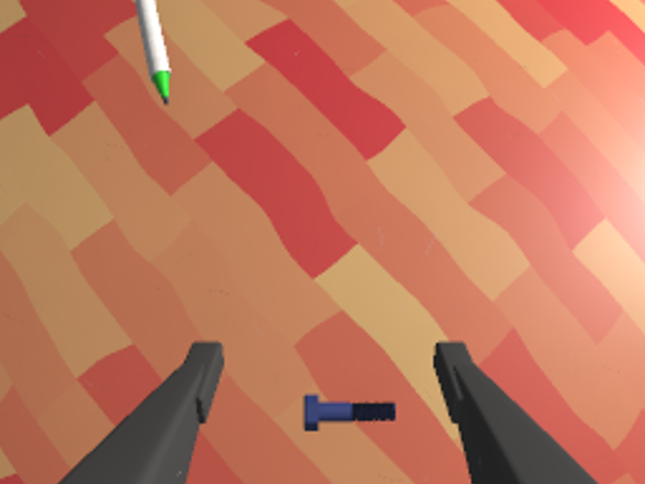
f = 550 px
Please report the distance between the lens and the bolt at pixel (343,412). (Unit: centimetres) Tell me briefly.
Looks like 19.9 centimetres.

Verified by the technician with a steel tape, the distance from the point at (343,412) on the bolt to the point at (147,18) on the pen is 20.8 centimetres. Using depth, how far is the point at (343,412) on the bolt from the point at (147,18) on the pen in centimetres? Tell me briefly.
I get 20.8 centimetres.

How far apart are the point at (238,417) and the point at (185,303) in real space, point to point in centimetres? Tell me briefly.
I get 5.1 centimetres.

